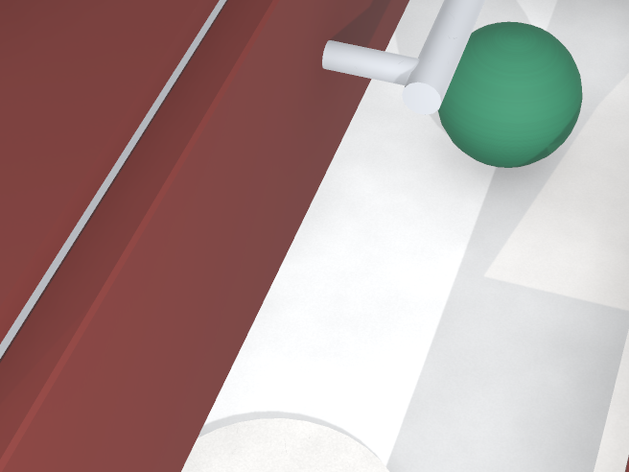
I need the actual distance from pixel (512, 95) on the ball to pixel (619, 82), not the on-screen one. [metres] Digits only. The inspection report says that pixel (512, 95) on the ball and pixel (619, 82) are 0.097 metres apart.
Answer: 0.097
